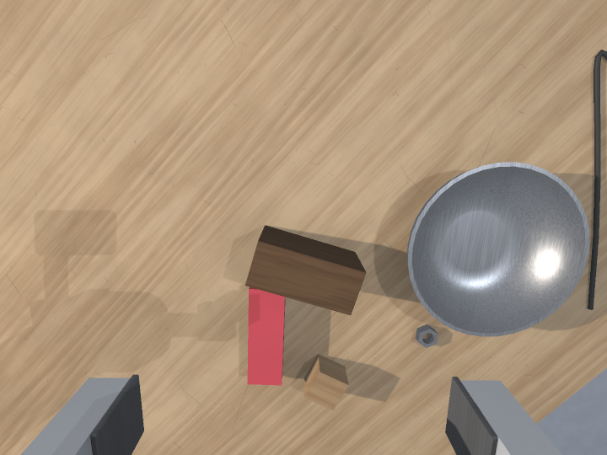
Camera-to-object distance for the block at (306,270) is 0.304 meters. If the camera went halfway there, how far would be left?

0.152 meters

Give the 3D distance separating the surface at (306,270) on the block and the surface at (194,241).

0.126 meters

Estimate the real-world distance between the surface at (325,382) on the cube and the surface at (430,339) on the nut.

0.118 meters

